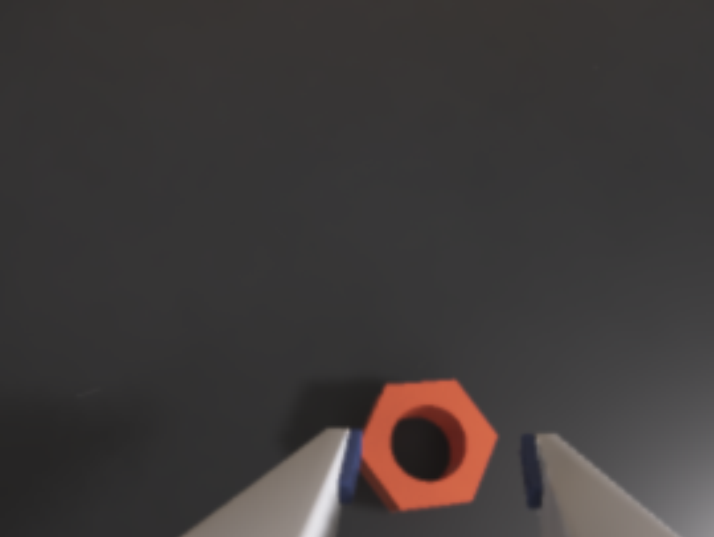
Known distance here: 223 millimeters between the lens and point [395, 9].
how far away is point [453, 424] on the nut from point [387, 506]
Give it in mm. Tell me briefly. Straight line: 26 millimeters.
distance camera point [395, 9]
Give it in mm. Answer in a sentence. That's 223 millimeters.
